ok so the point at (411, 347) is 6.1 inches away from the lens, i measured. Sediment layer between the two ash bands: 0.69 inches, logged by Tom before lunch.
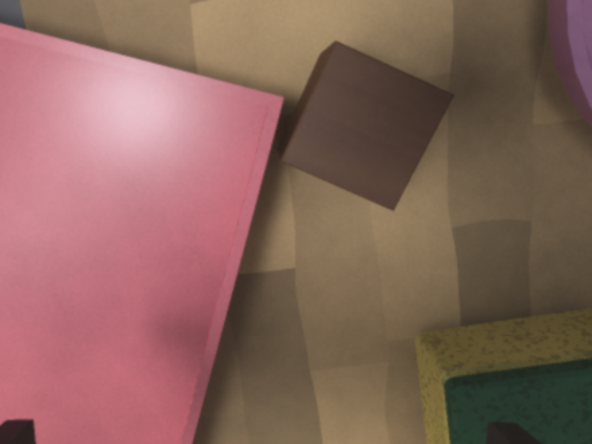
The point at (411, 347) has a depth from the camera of 6.1 inches.
